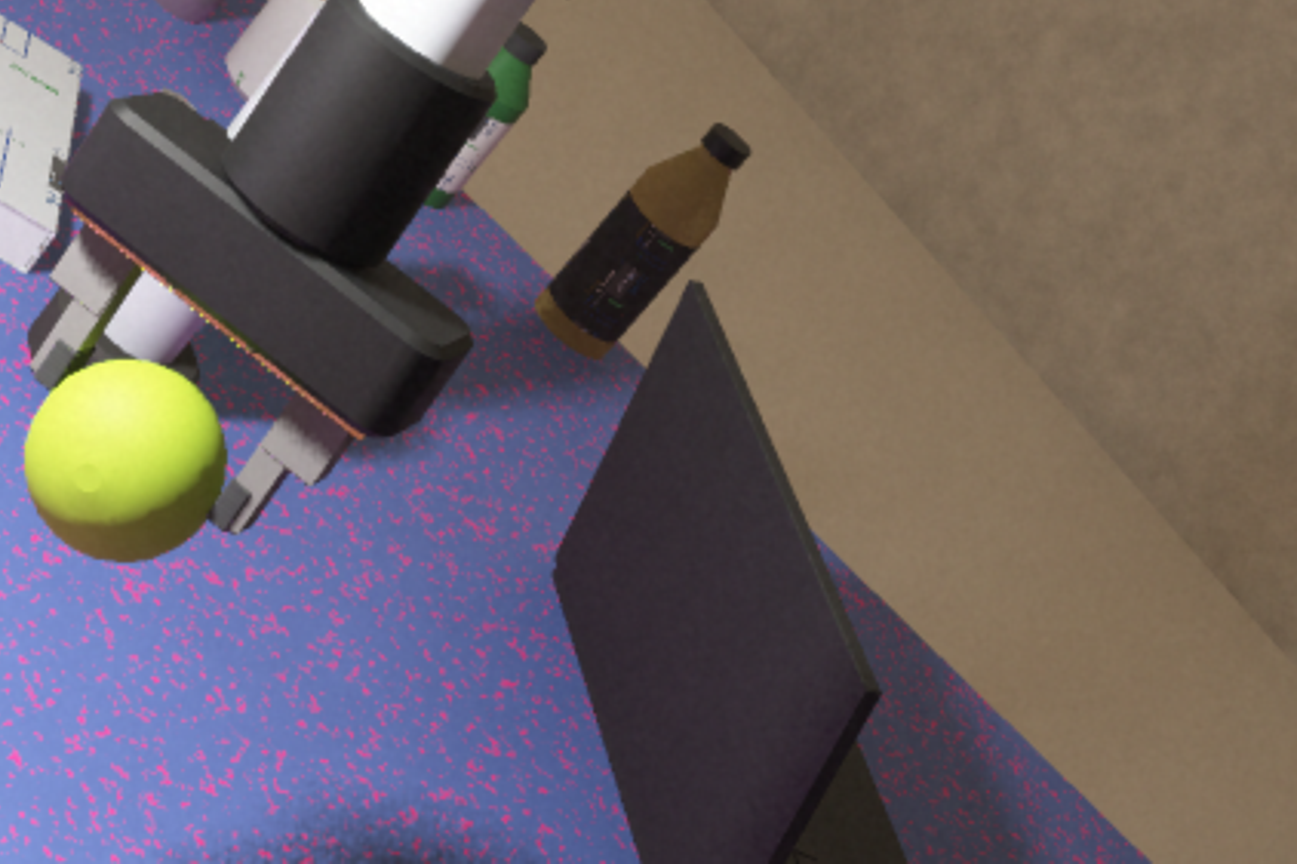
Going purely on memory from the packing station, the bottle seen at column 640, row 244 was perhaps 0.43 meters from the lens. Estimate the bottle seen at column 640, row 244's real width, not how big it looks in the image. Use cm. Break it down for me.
Distance from the camera ~ 175.3 cm
Endpoints: (616, 209), (681, 265)
Size in the image = sqrt((681 - 616)**2 + (265 - 209)**2) = 86 px
Focal length ~ 2790 px
Actual size = distance from the camera * size in the image / focal length = 175.3 * 86 / 2790 = 5.4 cm
